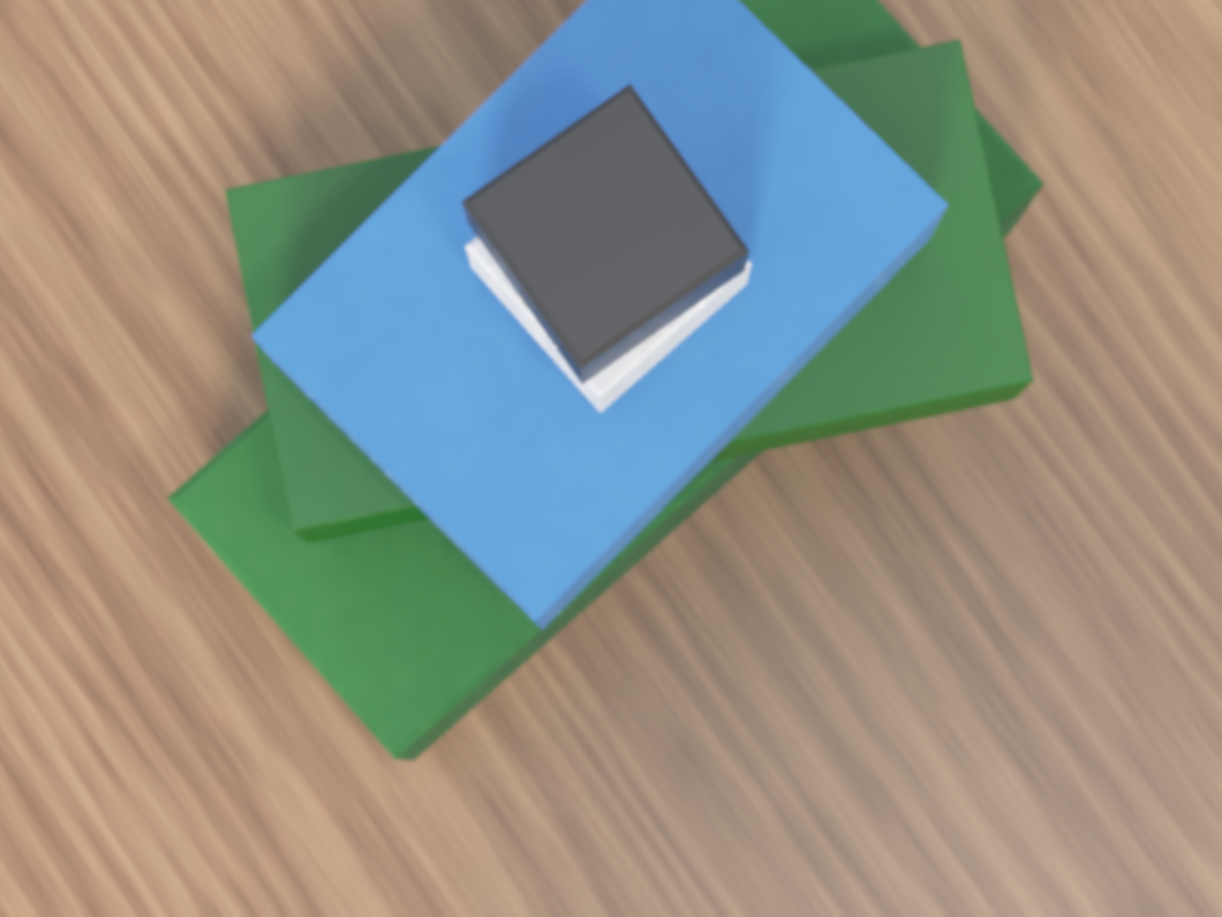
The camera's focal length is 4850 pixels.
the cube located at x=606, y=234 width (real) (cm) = 3
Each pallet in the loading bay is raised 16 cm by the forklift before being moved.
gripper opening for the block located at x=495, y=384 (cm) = 6
